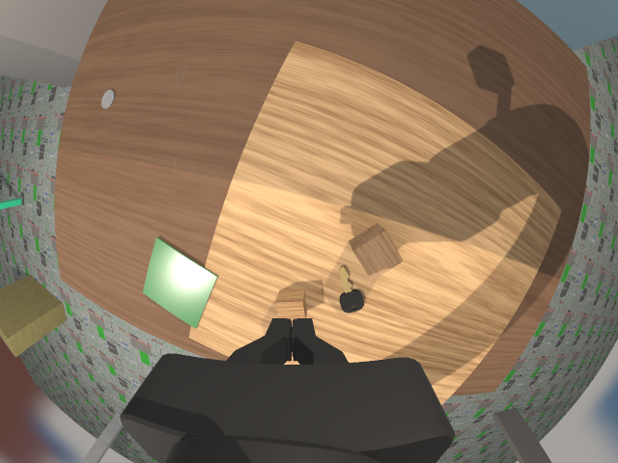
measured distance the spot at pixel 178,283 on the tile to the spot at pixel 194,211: 3 in.
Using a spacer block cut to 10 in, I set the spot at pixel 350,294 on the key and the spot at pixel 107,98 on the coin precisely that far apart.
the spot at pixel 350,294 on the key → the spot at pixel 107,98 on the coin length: 10 in.
